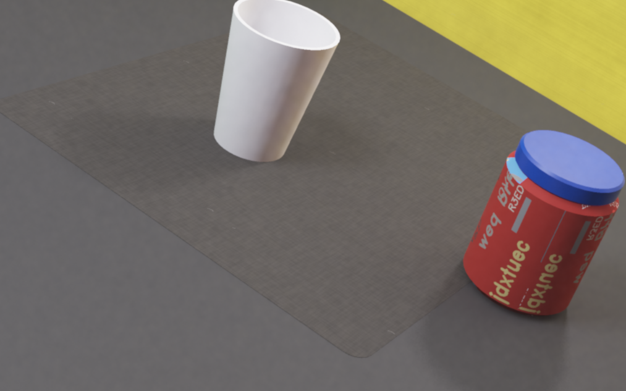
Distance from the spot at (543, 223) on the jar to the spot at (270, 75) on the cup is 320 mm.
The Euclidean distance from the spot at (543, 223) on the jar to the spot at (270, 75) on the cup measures 320 mm.
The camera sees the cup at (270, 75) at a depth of 1279 mm.
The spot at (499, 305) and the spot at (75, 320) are 443 mm apart.
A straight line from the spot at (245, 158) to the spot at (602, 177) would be 386 mm long.
